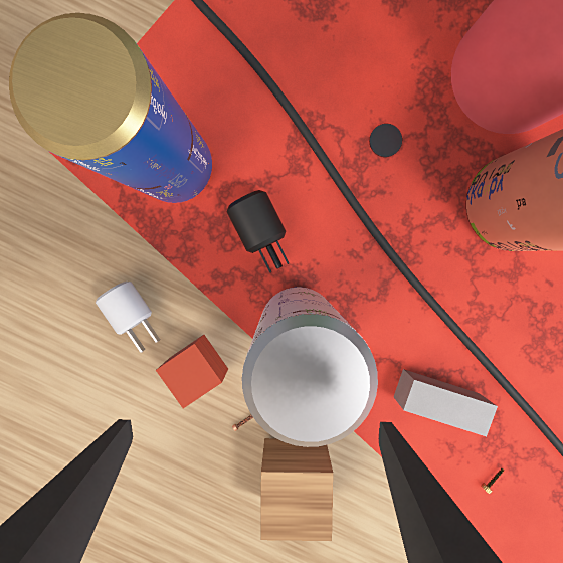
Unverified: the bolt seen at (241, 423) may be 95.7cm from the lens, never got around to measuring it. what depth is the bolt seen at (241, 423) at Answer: 28.6cm
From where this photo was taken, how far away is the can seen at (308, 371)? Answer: 15cm
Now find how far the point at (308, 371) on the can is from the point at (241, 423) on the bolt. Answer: 15.7cm
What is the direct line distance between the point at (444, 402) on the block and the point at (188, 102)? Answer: 26.8cm
